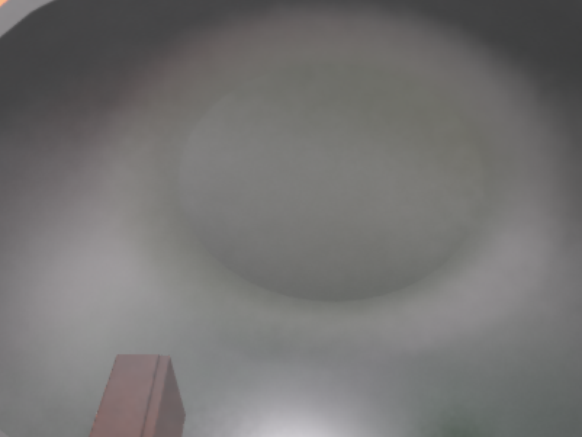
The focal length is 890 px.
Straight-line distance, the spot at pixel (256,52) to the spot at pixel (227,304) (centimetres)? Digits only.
6.8
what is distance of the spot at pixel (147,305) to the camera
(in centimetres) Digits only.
20.4
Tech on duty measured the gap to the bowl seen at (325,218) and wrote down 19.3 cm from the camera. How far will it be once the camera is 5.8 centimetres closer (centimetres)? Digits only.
13.5
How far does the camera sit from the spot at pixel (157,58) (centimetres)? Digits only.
16.4
